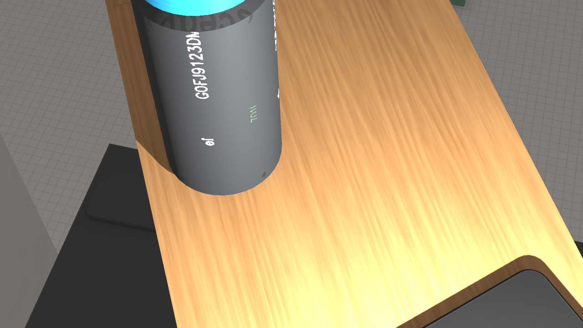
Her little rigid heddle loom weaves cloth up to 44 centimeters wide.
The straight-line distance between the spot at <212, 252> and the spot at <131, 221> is 65 centimeters.
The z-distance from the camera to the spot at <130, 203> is 113 centimeters.
